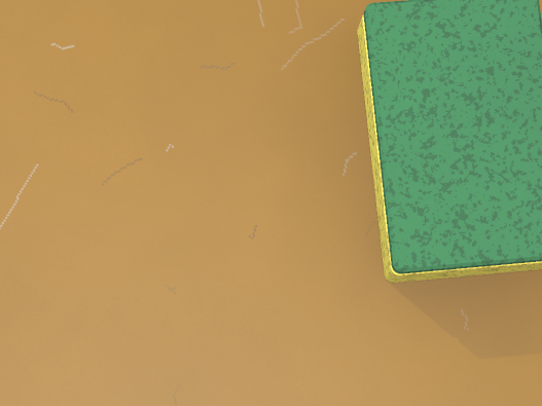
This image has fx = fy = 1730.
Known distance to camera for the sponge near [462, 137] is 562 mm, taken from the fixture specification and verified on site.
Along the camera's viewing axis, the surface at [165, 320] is 572 mm out.
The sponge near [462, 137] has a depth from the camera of 562 mm.
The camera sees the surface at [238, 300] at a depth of 574 mm.
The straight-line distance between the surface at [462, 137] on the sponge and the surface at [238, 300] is 92 mm.
